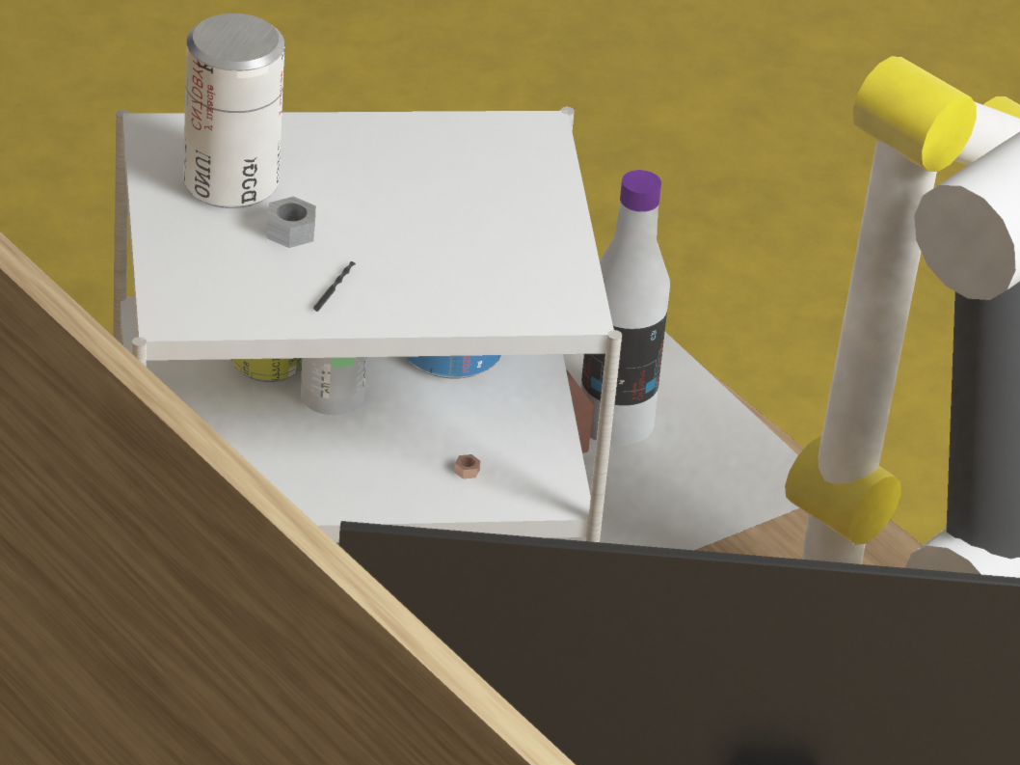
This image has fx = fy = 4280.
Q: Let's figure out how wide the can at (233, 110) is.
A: ~6 cm
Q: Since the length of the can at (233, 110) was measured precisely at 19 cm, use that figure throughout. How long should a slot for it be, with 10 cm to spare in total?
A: 29 cm
